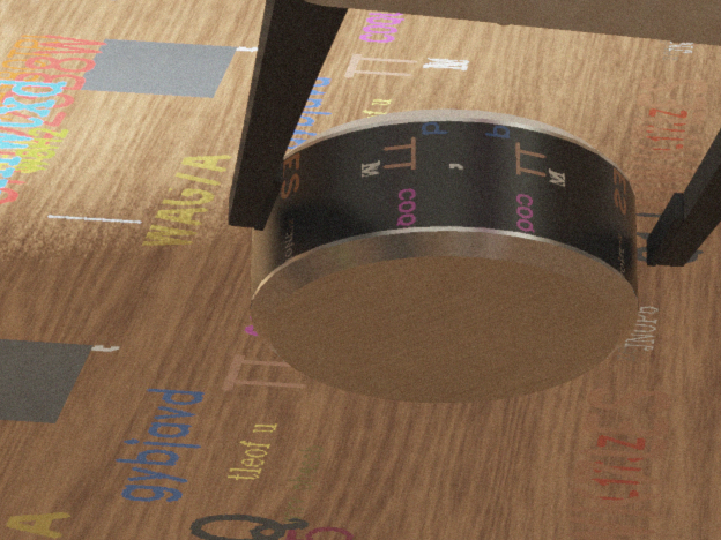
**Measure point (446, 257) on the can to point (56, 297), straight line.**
around 18.5 inches

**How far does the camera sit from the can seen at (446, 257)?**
around 35 inches

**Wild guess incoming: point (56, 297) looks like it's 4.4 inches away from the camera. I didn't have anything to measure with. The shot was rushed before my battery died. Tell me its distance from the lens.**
around 52.9 inches

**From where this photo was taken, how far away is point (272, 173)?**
around 34.9 inches

